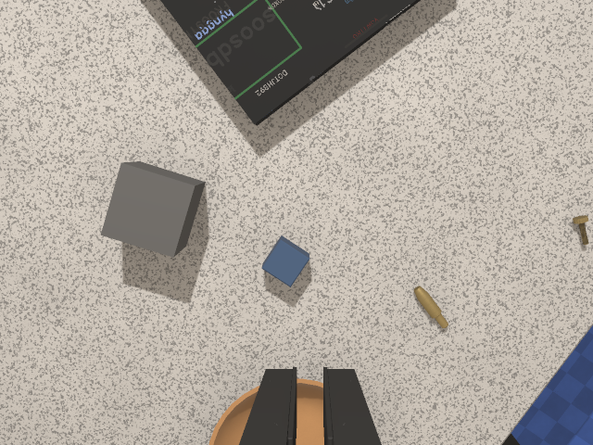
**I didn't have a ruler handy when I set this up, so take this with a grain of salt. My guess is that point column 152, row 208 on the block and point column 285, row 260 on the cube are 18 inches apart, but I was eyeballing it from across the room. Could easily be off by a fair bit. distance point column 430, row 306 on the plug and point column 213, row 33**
9 inches

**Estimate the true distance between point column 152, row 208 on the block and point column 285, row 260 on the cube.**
3.6 inches

